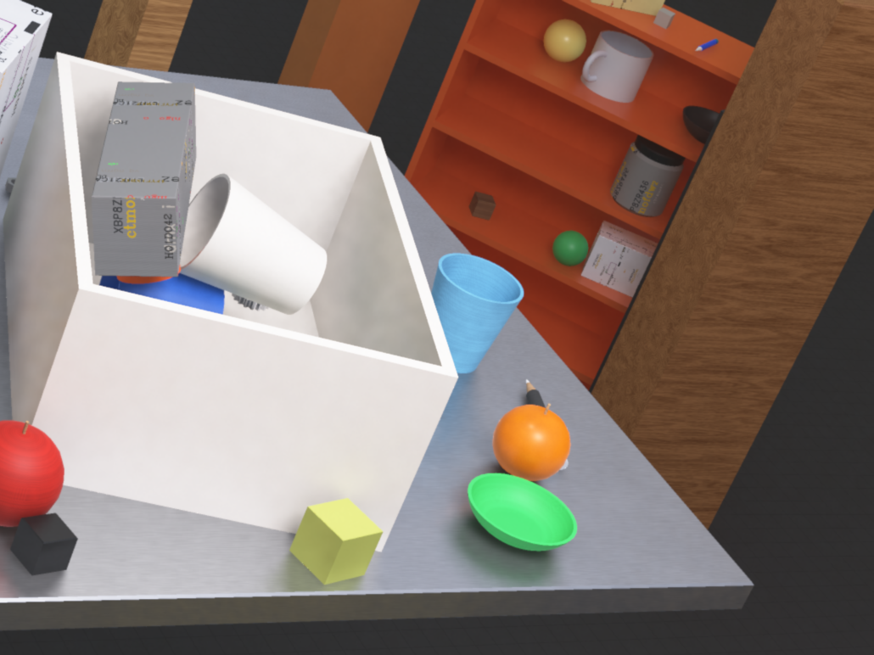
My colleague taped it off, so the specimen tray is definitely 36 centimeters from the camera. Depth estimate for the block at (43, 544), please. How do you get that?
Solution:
Actual size ≈ 5.1 cm
Endpoints: (10, 549), (77, 538)
Apparent size = √((77 − 10)² + (549 − 538)²) = 68 px
Focal length ≈ 2490 px
Depth = focal length × actual size ÷ apparent size = 2490 × 5.1 ÷ 68 = 186.8 cm
